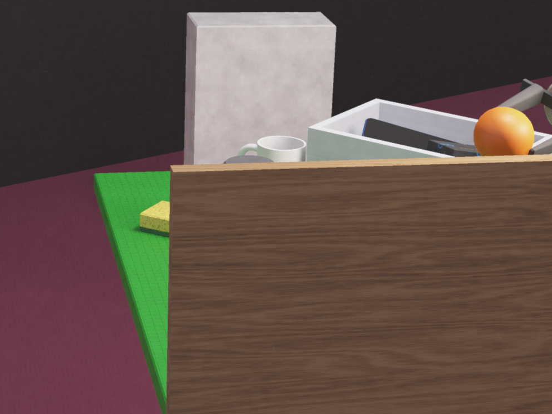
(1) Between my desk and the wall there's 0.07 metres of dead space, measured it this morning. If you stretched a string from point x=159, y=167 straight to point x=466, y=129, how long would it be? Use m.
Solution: approximately 3.14 metres
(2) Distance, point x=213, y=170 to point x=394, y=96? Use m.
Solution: approximately 4.74 metres
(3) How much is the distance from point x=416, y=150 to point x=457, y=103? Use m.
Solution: approximately 4.24 metres
